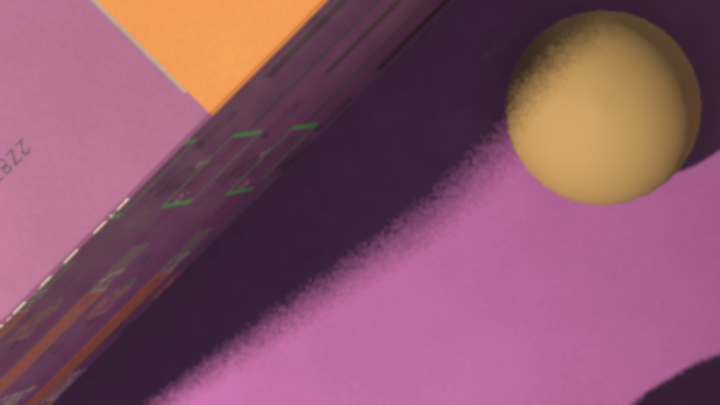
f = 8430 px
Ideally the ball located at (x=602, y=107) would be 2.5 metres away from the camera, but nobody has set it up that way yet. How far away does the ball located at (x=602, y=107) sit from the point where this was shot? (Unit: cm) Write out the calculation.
Actual span ≈ 3.9 cm
Edges: (522, 161), (683, 54)
Span in the image = √((683 - 522)² + (161 - 54)²) = 193 px
Depth = focal length · actual span / span in the image = 8430 · 3.9 / 193 = 170.3 cm
